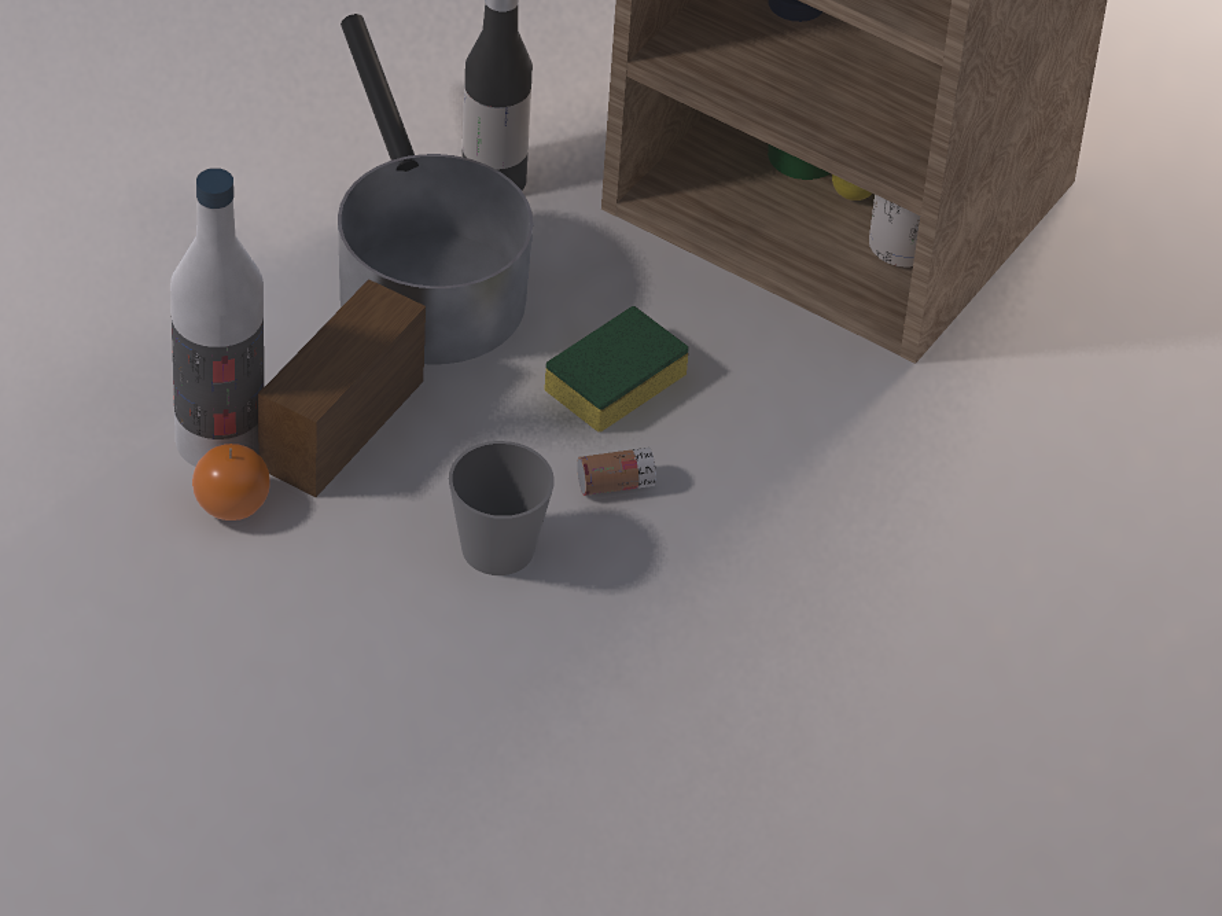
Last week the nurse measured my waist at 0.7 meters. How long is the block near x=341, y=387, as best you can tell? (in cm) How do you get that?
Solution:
Depth ≈ 342.6 cm
Opposite edges: (267, 466), (418, 303)
Size in the image = √((418 - 267)² + (466 - 303)²) = 222 px
Focal length ≈ 4050 px
Real size = depth · size in the image / focal length = 342.6 · 222 / 4050 = 18.8 cm
